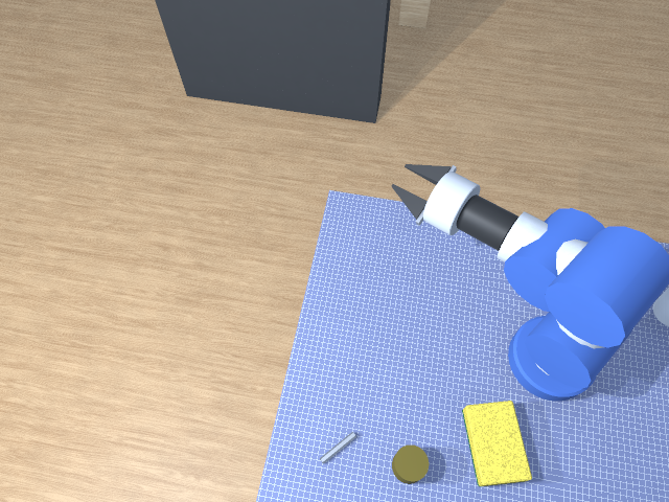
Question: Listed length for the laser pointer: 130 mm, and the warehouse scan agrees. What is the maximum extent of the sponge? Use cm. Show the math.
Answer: Distance ≈ 76.9 cm
Endpoints: (488, 403), (505, 483)
Size in pixels = √((505 - 488)² + (483 - 403)²) = 82 px
Focal length ≈ 540 px
Actual size = distance · size in pixels / focal length = 76.9 · 82 / 540 = 11.7 cm
